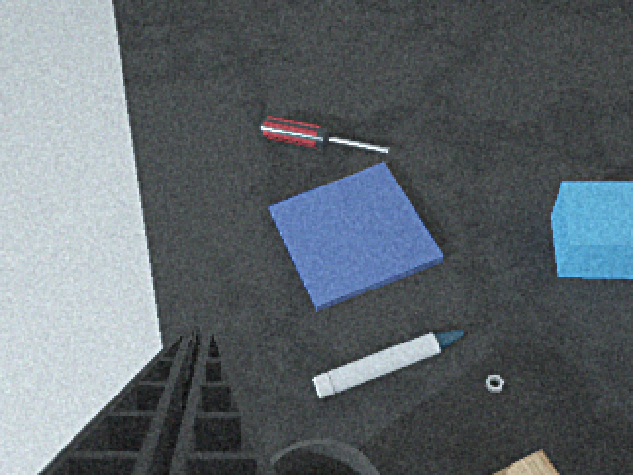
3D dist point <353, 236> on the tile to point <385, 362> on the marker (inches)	4
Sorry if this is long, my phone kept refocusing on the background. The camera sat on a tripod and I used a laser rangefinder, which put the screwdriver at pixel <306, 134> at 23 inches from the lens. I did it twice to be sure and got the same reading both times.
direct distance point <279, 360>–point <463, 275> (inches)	6
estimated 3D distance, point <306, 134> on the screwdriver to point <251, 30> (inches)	7
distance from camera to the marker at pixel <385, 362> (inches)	18
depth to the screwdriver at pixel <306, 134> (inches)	23
